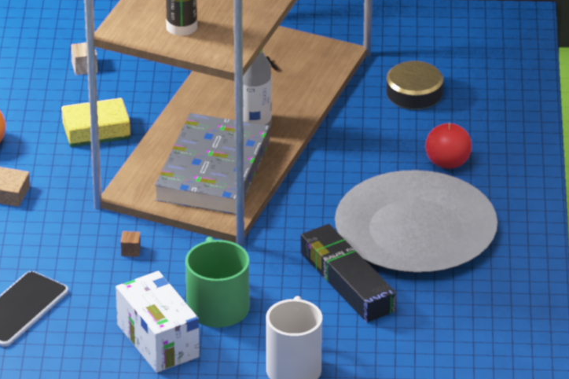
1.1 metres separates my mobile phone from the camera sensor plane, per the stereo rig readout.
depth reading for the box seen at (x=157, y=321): 4.3 metres
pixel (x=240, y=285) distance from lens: 4.4 metres
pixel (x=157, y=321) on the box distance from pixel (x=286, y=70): 0.7 metres
